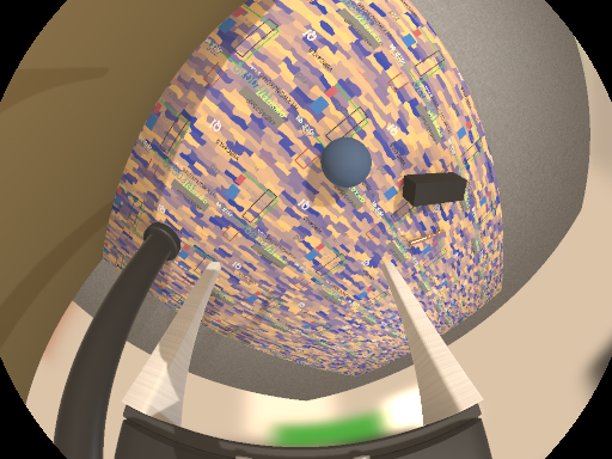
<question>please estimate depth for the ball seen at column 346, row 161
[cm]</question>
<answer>Close to 24.7 cm.</answer>
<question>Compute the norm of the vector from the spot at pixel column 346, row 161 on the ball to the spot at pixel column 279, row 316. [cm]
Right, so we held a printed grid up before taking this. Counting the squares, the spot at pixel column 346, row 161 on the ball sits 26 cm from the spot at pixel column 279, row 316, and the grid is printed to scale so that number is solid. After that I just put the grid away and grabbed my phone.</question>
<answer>Based on your figure, 26 cm.</answer>
